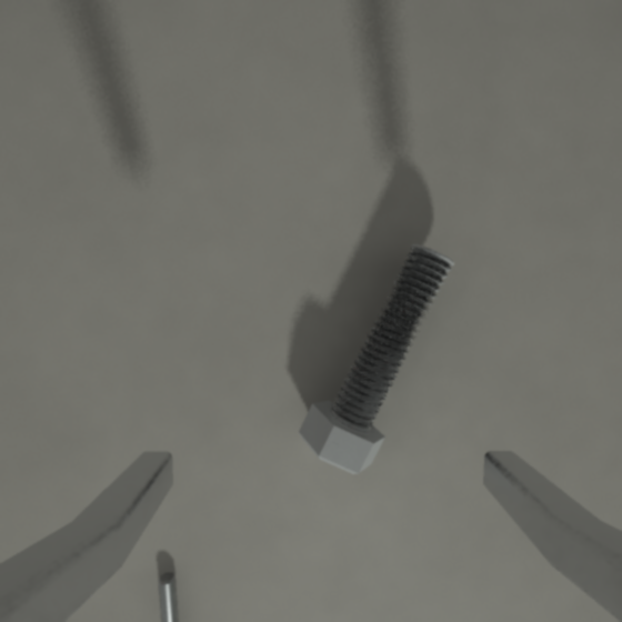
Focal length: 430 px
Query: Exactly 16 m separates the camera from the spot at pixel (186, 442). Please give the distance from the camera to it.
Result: It looks closer to 16.3 centimeters, so I'd double-check that 16 m.
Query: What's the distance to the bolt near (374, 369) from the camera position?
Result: 14.3 centimeters.
